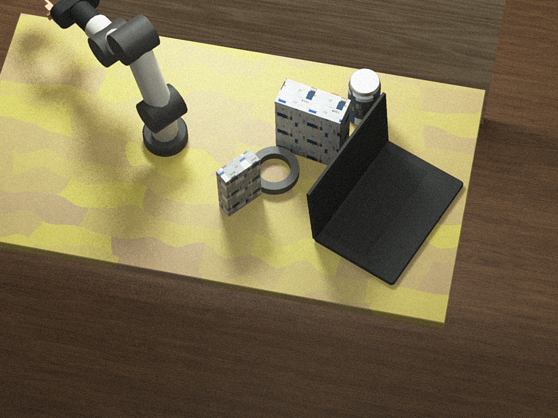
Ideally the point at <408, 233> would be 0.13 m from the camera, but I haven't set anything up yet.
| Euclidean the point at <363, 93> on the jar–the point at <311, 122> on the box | 0.15 m |
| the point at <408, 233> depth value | 3.76 m |
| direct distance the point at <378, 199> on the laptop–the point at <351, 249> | 0.14 m |
